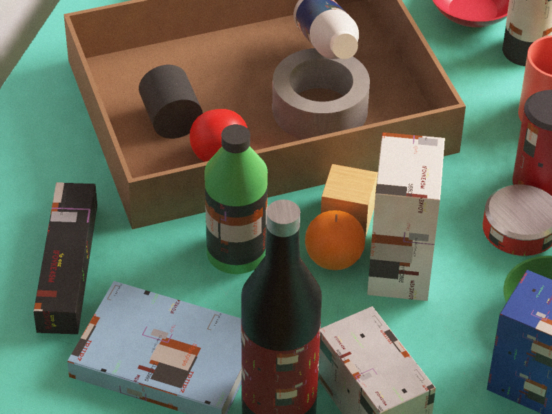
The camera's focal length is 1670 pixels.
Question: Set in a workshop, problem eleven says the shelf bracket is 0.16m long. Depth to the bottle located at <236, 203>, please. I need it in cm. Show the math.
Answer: True span ≈ 6.5 cm
Opposite edges: (205, 199), (266, 199)
Span in pixels = 266 - 205 = 61 px
Depth = focal length × true span / span in pixels = 1670 × 6.5 / 61 = 178.0 cm
